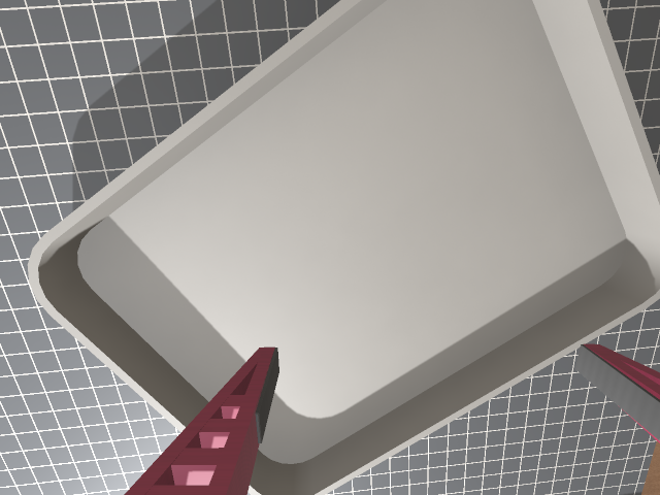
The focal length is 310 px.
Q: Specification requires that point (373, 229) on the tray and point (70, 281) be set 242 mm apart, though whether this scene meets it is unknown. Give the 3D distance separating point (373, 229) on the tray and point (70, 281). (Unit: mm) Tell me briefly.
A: It's about 177 mm.
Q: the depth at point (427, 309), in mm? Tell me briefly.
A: Somewhere near 204 mm.
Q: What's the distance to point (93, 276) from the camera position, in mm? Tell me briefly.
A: Maybe 184 mm.
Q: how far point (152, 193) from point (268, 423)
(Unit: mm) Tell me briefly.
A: approx 174 mm
